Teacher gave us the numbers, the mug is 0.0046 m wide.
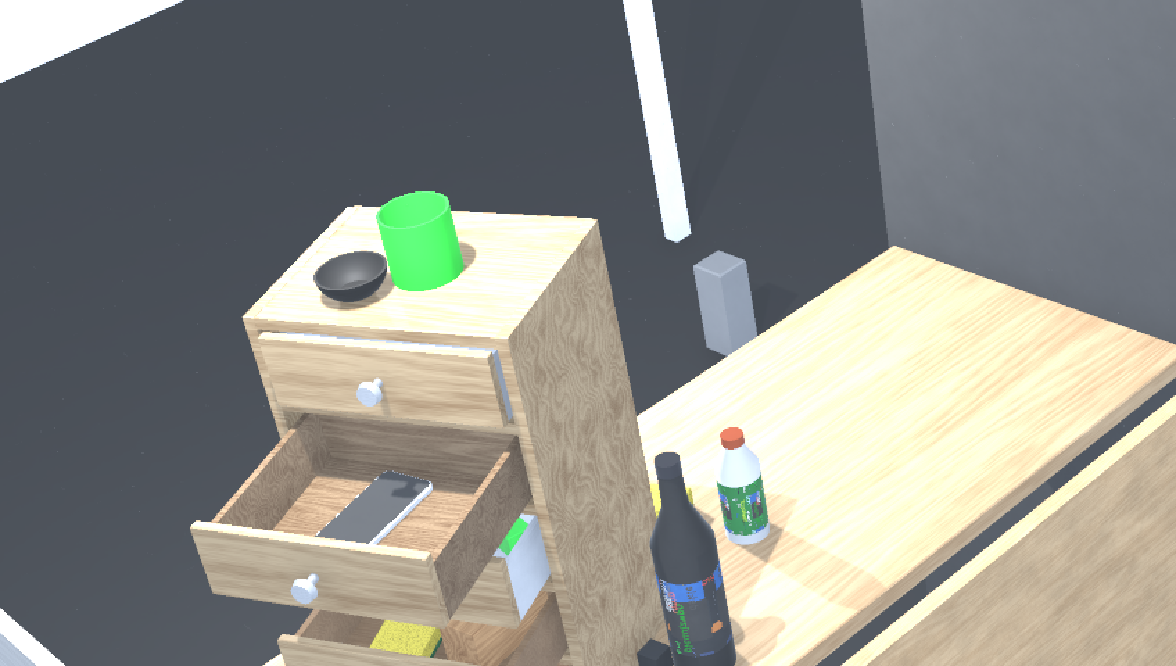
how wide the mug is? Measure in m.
It looks closer to 0.08 m, so I'd double-check that 0.0046 m.
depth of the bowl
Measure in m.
about 2.16 m
